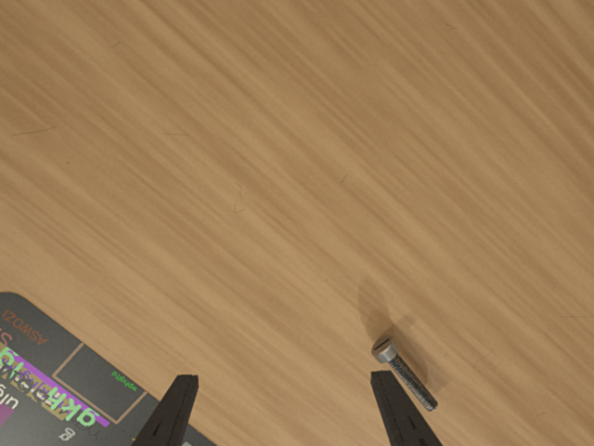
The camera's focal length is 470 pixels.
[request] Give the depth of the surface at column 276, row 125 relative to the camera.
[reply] 23.9 centimeters
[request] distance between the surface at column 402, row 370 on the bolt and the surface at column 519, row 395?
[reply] 7.9 centimeters
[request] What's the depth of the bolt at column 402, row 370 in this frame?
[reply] 25.9 centimeters
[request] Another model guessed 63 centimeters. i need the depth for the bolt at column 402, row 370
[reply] 25.9 centimeters
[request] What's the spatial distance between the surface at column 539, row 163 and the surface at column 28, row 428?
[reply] 32.3 centimeters
